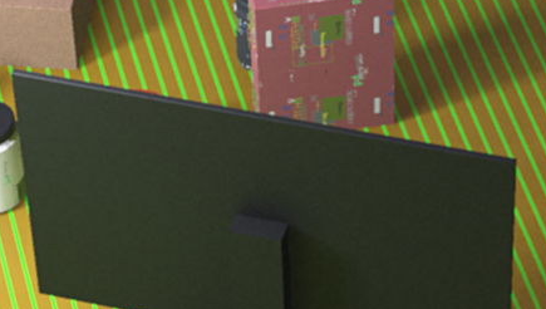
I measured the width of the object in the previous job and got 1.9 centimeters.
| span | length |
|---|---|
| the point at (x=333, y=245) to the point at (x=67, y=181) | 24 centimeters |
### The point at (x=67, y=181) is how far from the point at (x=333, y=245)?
24 centimeters

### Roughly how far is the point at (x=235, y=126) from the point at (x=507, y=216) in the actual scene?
24 centimeters

